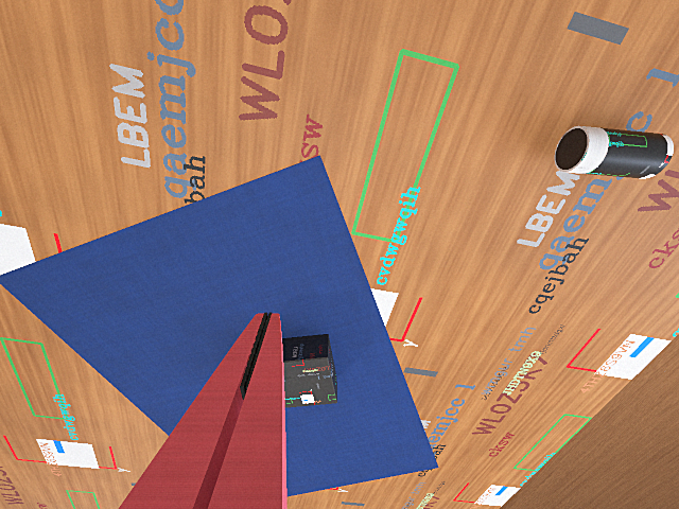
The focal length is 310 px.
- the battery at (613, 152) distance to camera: 172 mm
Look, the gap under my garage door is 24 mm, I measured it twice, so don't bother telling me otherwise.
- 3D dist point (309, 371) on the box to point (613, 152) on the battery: 248 mm
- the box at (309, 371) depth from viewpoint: 254 mm
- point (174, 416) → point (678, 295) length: 478 mm
